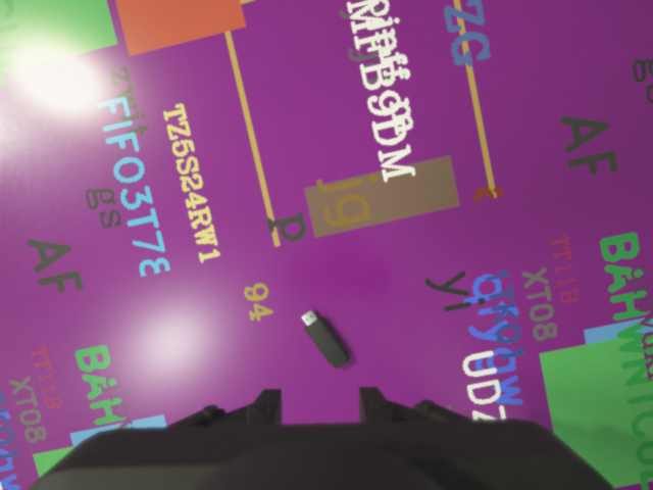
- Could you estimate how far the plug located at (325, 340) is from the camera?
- 24.3 cm
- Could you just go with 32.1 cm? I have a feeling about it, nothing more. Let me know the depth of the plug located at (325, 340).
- 24.3 cm
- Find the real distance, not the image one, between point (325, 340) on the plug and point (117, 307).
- 13.7 cm
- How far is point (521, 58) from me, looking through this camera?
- 23.1 cm
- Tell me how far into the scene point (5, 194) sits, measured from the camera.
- 24.9 cm
